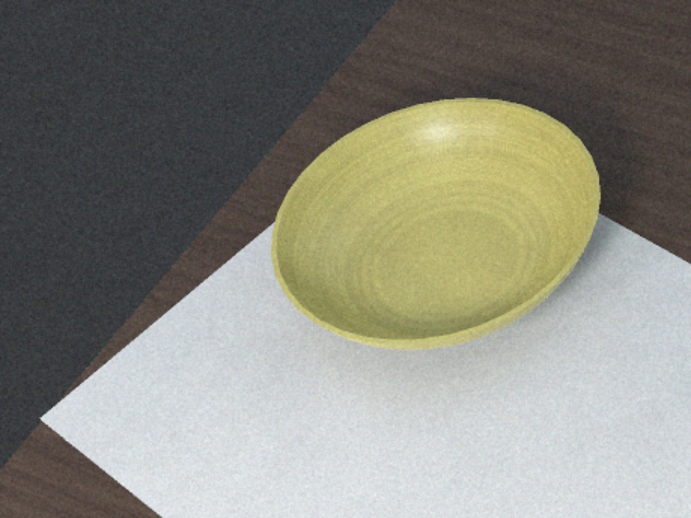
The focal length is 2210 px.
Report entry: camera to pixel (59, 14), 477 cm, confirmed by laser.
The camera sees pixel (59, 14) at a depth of 477 cm.
